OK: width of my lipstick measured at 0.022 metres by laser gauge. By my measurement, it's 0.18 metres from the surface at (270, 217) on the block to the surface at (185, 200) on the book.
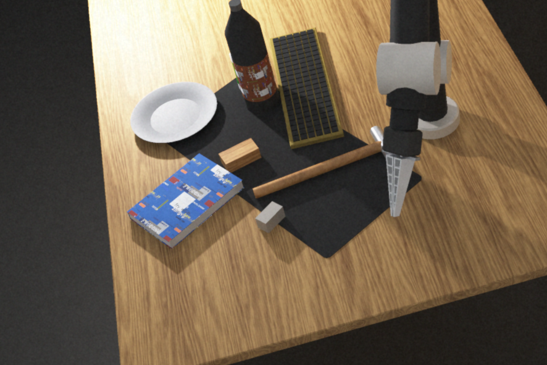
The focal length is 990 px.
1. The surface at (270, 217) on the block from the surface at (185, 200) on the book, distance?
0.18 metres, going by the figure you gave.
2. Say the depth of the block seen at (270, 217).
It's 1.76 metres away.
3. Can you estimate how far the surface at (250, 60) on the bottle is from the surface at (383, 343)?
0.86 metres
